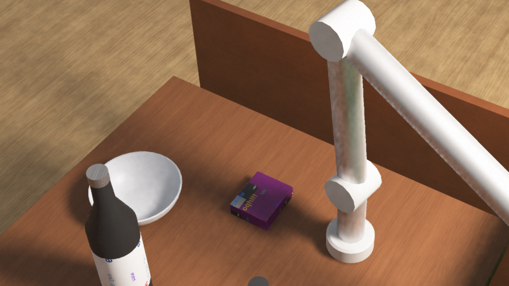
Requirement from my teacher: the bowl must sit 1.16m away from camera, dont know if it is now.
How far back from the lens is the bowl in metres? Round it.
About 1.47m.

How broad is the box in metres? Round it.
I'd estimate 0.08m.

